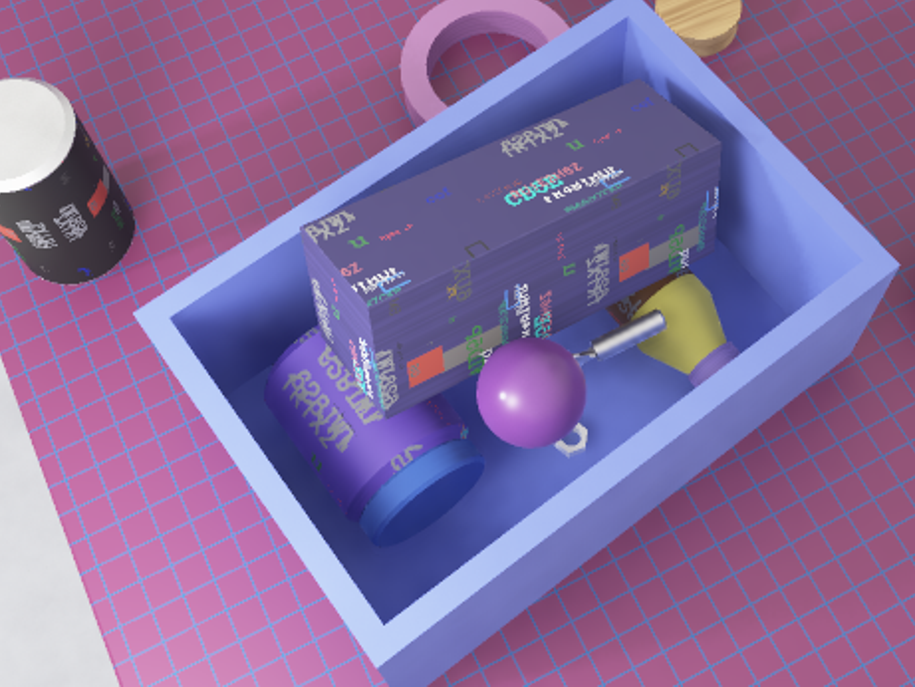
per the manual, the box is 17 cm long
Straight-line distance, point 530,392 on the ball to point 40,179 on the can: 21 cm.
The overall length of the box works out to 17 cm.
